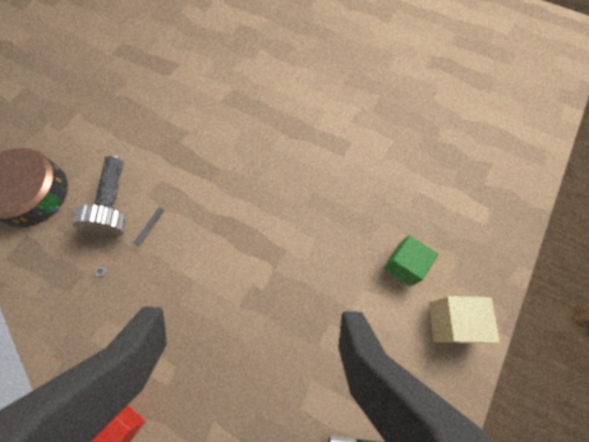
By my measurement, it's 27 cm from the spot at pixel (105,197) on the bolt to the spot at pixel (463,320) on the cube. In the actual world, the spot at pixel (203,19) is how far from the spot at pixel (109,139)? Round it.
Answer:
About 17 cm
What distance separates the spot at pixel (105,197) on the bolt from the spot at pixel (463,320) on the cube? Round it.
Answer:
27 cm
